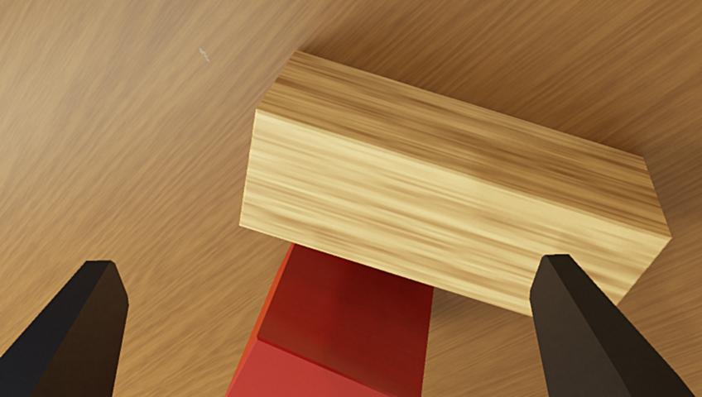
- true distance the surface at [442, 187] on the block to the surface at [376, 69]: 5.4 cm
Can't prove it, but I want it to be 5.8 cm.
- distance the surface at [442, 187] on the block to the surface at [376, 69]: 5.4 cm
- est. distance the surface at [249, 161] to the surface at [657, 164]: 13.9 cm
